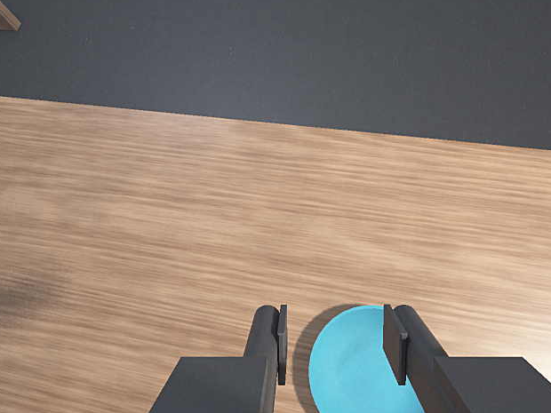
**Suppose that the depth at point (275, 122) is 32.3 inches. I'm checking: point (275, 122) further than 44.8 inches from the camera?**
No.

